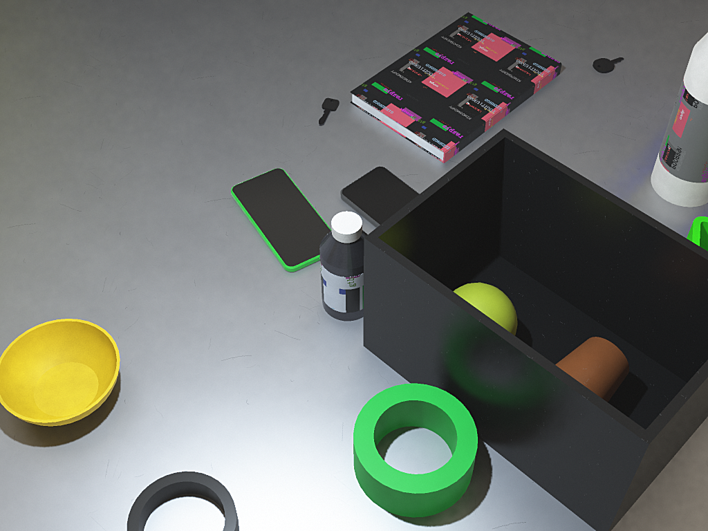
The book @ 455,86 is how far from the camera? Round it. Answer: 123 centimetres.
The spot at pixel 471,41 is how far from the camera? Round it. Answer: 129 centimetres or so.
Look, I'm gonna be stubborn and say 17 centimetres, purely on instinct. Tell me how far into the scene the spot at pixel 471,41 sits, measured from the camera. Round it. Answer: I'd say 129 centimetres.
